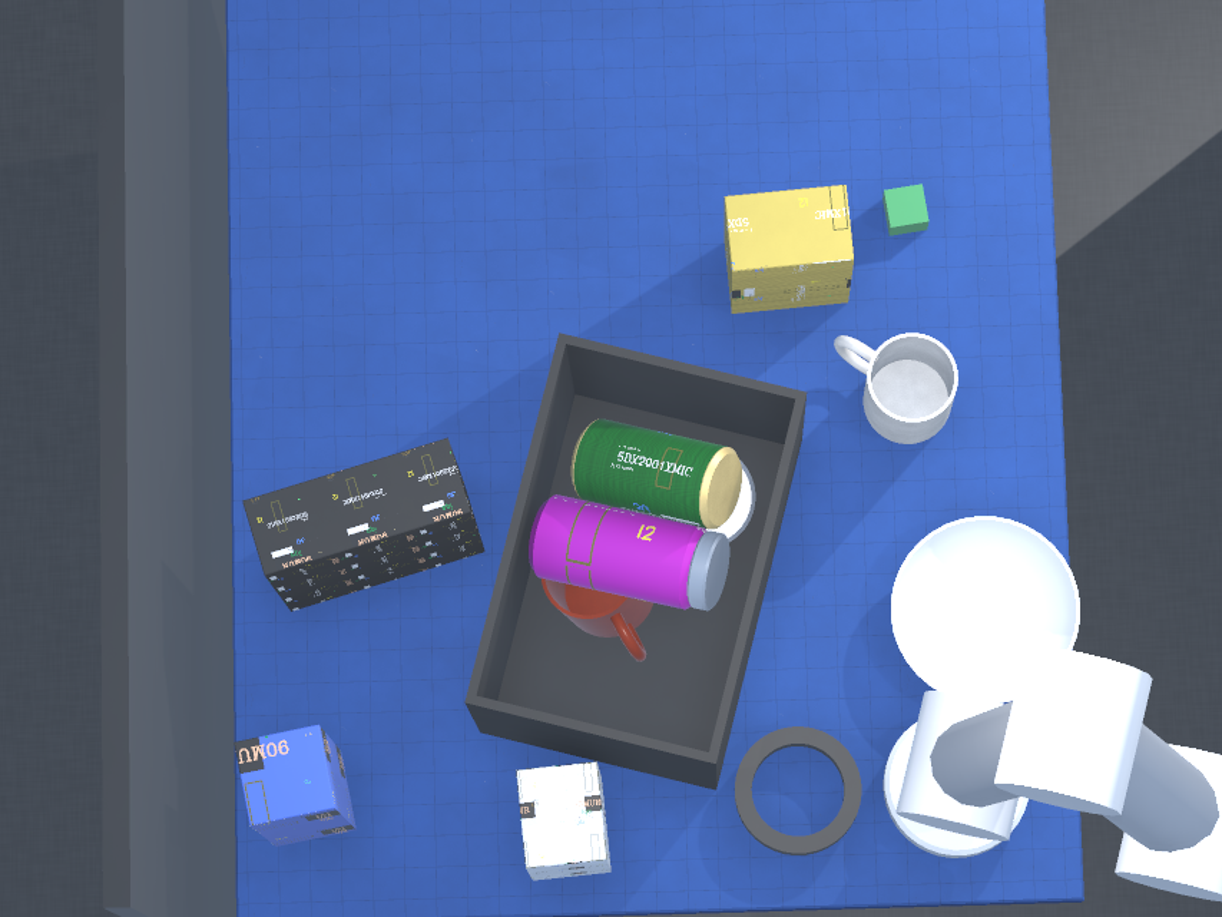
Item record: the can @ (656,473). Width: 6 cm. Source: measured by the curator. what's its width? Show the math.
Physical size ≈ 6.0 cm, as given
Answer: 6.0 cm
